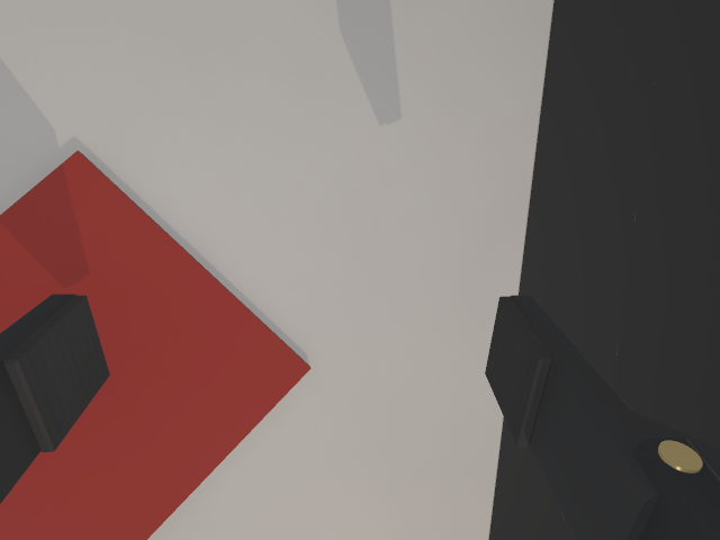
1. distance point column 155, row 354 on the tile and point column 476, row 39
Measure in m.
0.137 m
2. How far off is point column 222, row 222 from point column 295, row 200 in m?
0.022 m
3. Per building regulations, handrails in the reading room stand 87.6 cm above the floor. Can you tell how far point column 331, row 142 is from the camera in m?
0.13 m
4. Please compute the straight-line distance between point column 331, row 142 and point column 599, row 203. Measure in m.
1.224 m
